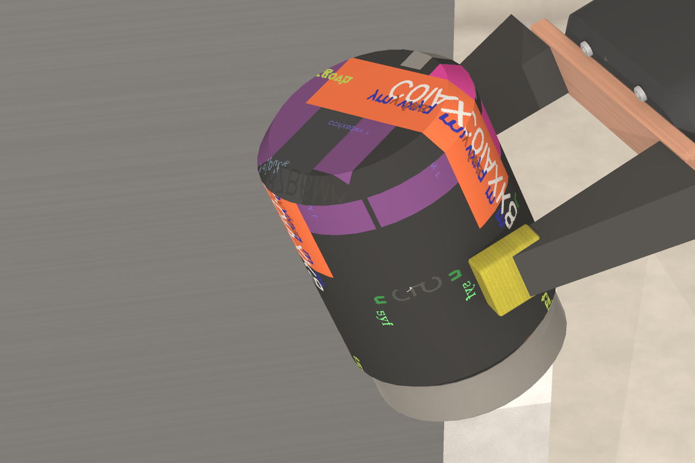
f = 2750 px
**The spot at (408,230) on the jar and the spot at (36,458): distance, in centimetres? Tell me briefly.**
Looks like 71.2 cm.

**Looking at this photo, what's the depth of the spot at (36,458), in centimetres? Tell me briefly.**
145.5 cm, roughly.

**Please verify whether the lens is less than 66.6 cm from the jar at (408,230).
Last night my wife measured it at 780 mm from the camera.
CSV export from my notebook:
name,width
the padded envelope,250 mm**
no

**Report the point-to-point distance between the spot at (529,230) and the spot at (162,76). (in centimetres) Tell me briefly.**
Straight line: 59.7 cm.

